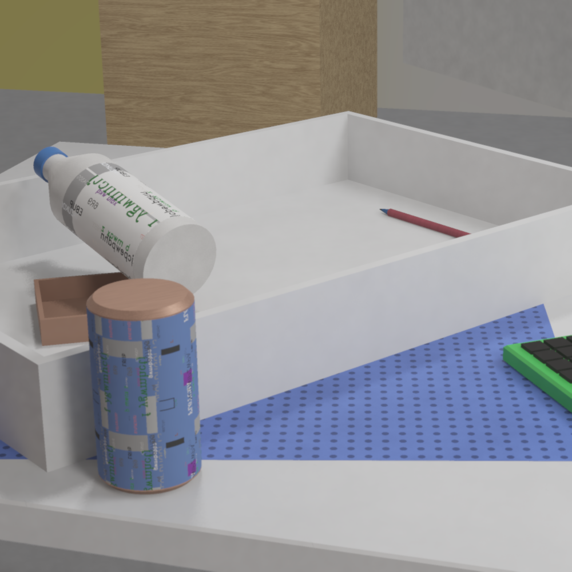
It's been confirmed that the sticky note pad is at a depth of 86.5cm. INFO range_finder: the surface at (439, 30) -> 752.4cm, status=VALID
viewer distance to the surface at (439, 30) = 752.4cm.
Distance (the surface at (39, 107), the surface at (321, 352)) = 594.5cm.
